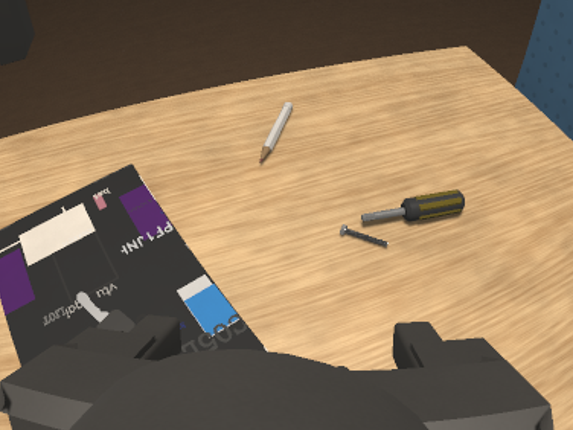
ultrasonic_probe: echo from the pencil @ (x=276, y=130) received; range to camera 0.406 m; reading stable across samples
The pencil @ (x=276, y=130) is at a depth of 0.406 m.
